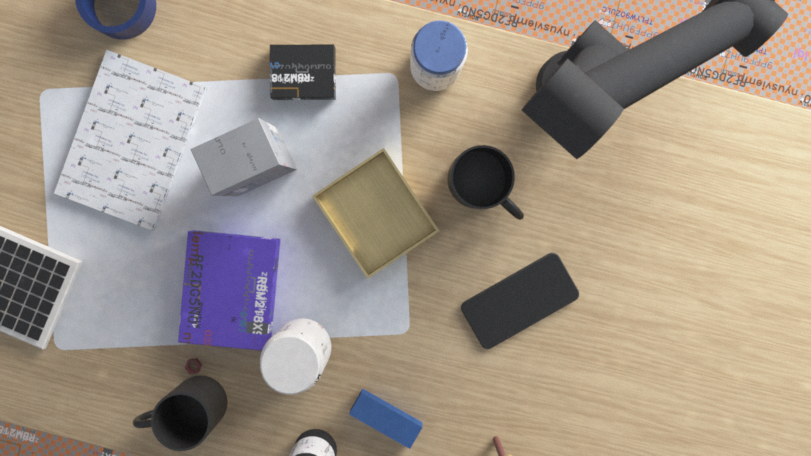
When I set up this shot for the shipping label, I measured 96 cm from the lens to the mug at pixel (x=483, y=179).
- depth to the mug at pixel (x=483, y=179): 96 cm.
